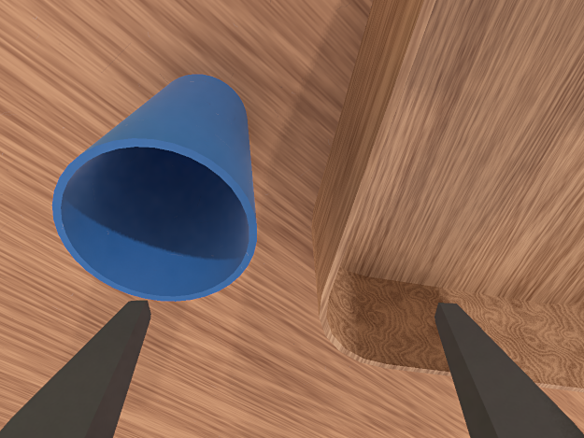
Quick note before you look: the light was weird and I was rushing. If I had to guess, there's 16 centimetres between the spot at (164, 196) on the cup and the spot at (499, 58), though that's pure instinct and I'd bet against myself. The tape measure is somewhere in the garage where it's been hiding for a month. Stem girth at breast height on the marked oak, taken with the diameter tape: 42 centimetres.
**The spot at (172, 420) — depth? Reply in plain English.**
The range from the camera to the spot at (172, 420) is 43.1 centimetres.

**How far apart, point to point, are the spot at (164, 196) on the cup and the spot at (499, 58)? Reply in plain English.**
A straight line from the spot at (164, 196) on the cup to the spot at (499, 58) would be 19.2 centimetres long.

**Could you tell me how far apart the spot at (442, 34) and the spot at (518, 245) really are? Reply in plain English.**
Between the spot at (442, 34) and the spot at (518, 245), the distance is 16.2 centimetres.

